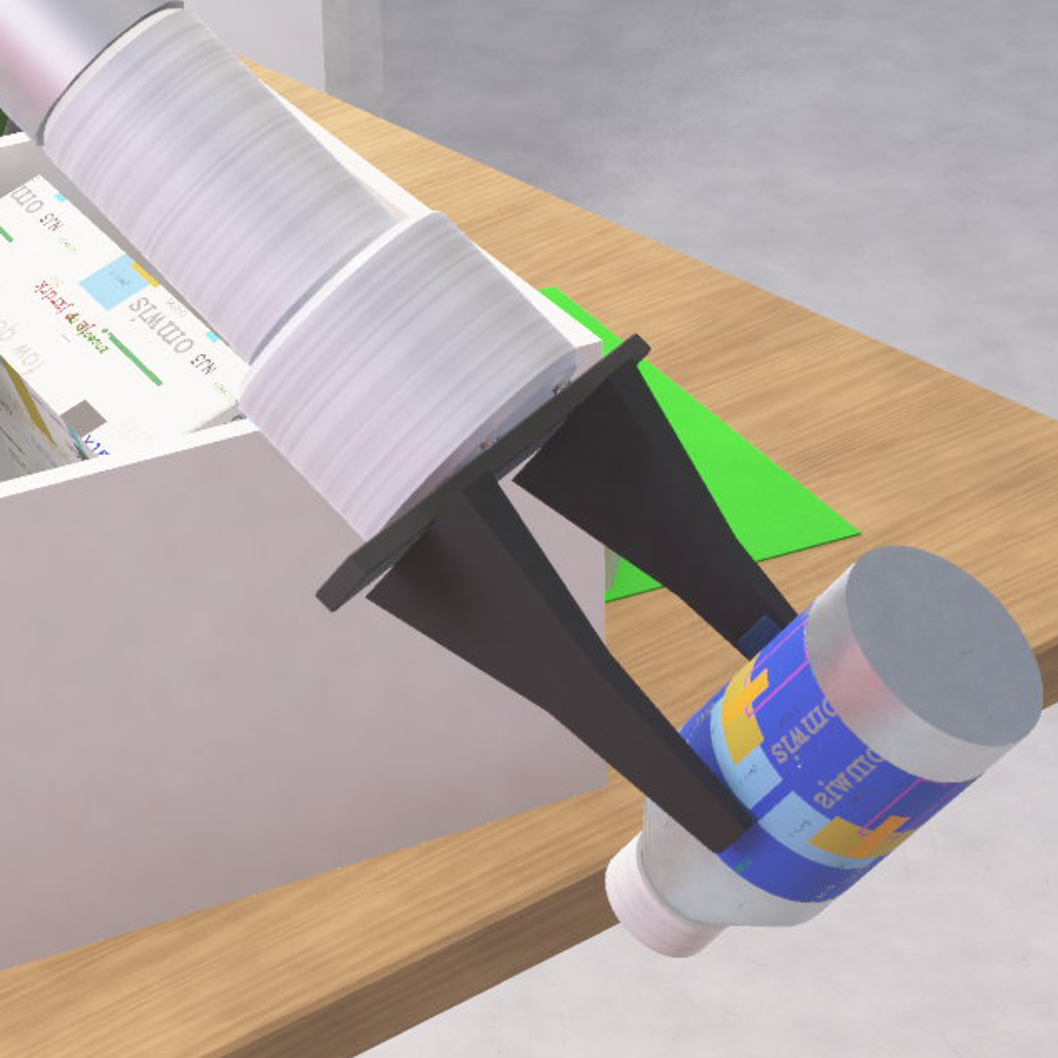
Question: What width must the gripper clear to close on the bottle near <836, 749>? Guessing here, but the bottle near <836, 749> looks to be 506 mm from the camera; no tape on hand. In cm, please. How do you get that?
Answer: Distance ≈ 85.4 cm
Endpoints: (732, 679), (892, 850)
Size in pixels = √((892 − 732)² + (850 − 679)²) = 234 px
Focal length ≈ 3820 px
Actual size = distance × size in pixels / focal length = 85.4 × 234 / 3820 = 5.2 cm
